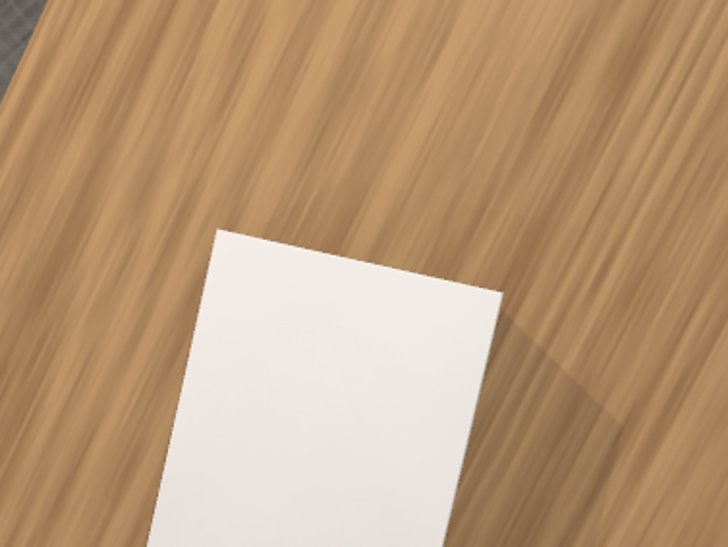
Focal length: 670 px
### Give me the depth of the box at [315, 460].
11.3 inches

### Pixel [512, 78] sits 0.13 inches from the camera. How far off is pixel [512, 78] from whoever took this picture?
I think there's been a mix-up: it looks like 13.4 inches, not 0.13 inches.

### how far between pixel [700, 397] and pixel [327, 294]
7.3 inches

